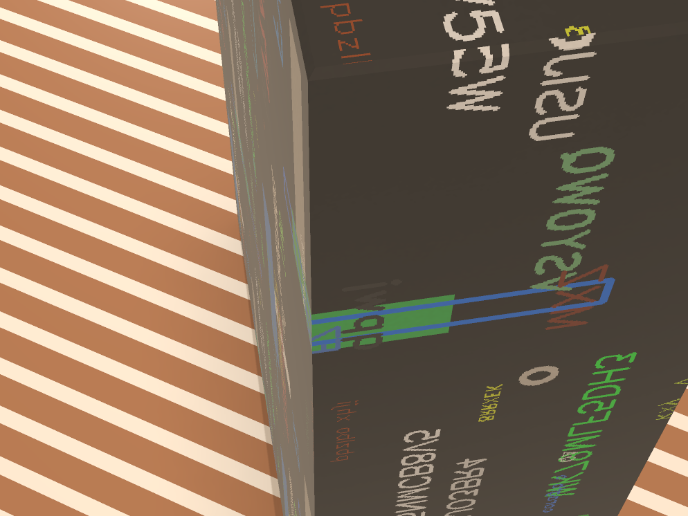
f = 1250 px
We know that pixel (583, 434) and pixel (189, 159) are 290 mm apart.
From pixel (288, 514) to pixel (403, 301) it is 192 mm.
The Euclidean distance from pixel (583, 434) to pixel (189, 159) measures 290 mm.
